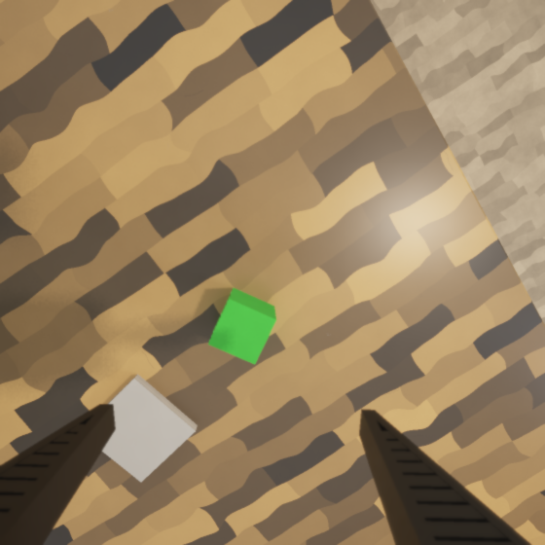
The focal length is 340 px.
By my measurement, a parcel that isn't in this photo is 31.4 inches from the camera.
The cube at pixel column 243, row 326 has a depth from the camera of 7.6 inches.
